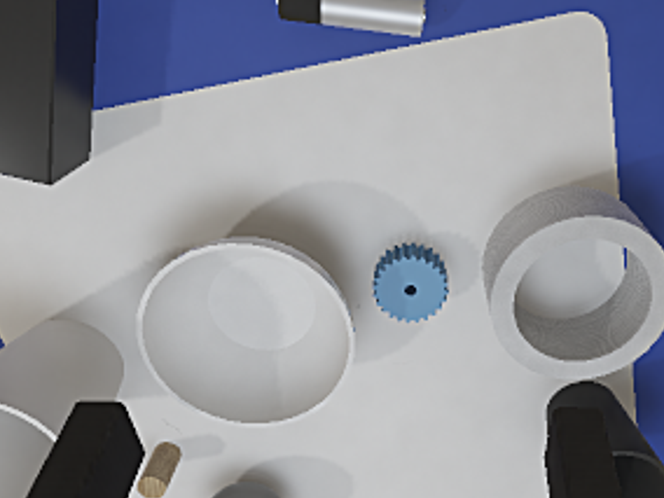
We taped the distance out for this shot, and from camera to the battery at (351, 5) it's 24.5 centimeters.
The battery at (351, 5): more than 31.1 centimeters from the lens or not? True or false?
False

